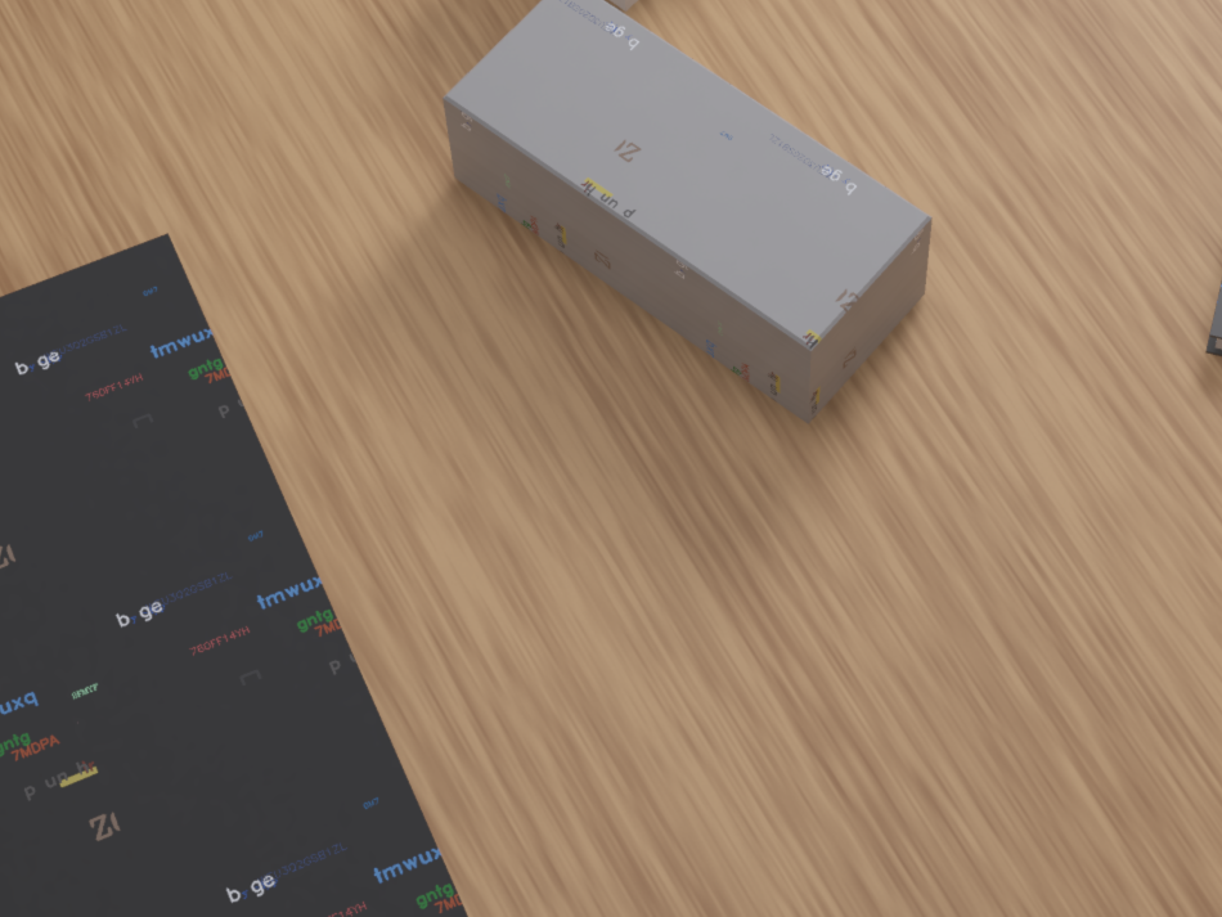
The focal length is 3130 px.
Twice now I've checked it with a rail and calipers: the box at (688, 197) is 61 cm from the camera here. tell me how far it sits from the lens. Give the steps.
Depth ≈ 61.0 cm (your figure)
So the depth is 61.0 cm.
